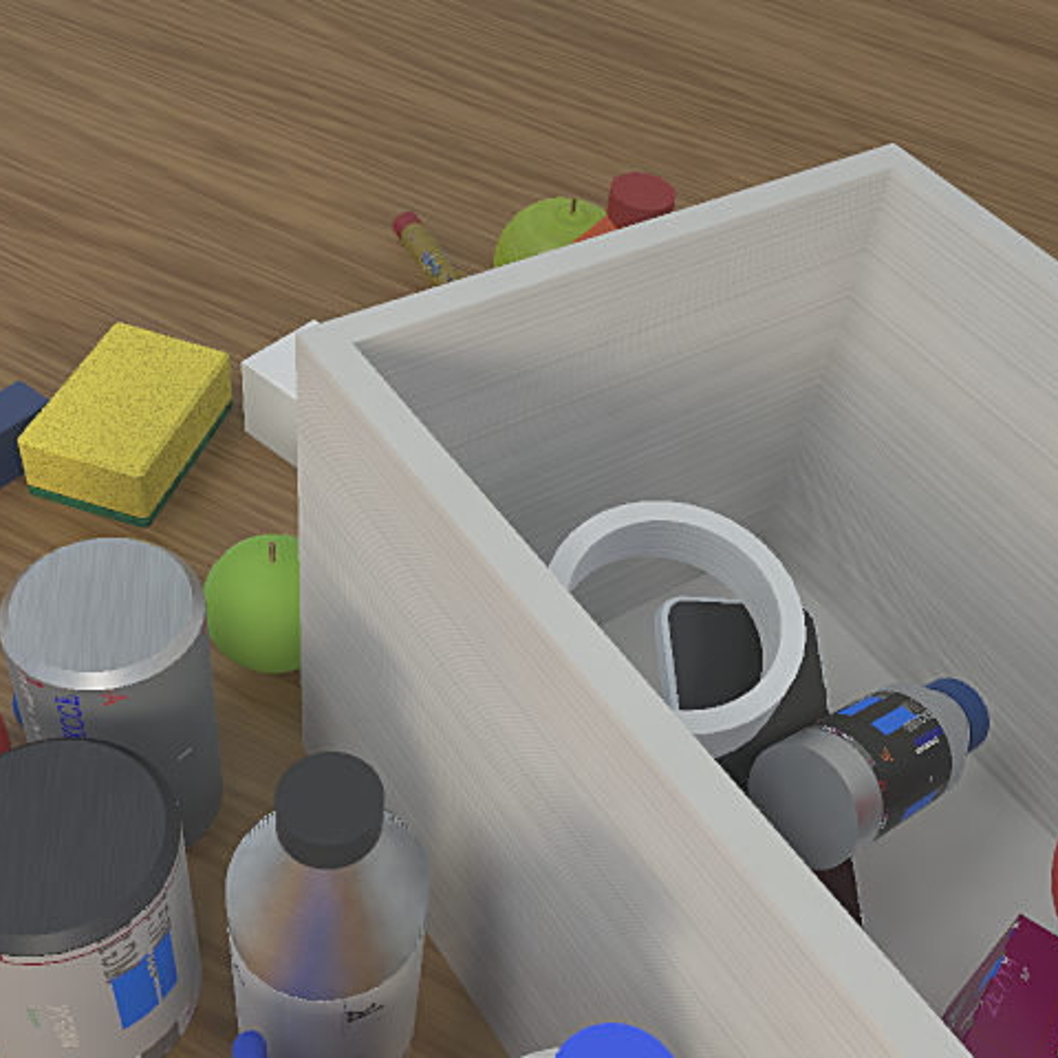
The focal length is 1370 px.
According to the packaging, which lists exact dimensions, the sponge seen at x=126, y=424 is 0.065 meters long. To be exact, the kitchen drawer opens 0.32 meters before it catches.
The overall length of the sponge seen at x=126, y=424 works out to 0.065 meters.
